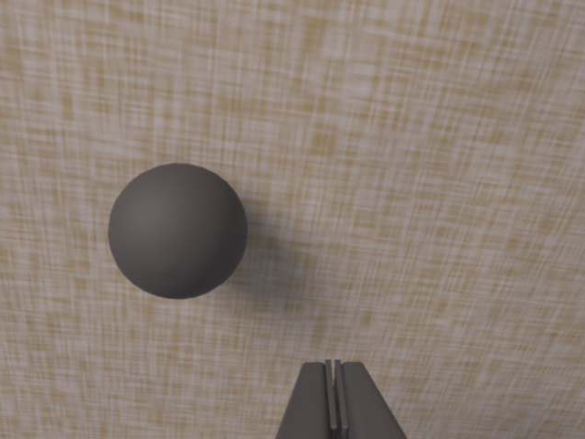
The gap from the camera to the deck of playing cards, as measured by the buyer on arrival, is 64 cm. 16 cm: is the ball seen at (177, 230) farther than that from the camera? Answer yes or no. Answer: No.
